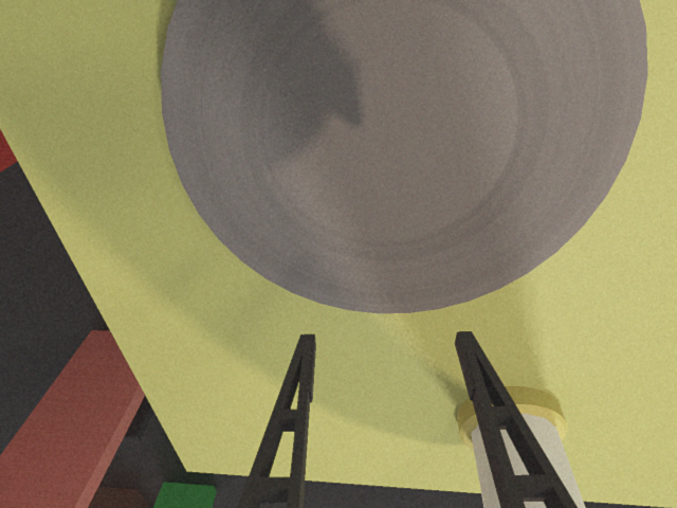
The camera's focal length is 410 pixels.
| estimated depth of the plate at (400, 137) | 217mm |
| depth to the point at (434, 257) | 258mm |
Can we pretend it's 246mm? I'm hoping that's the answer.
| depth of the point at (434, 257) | 258mm |
